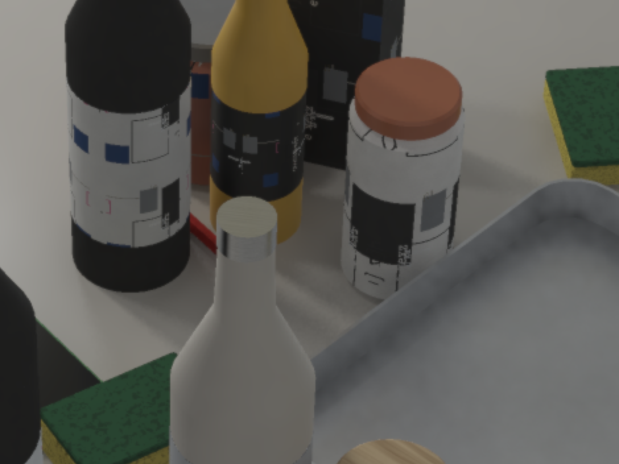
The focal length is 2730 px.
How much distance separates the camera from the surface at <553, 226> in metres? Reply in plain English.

The depth of the surface at <553, 226> is 1.79 m.

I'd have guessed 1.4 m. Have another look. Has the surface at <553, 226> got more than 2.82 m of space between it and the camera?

no

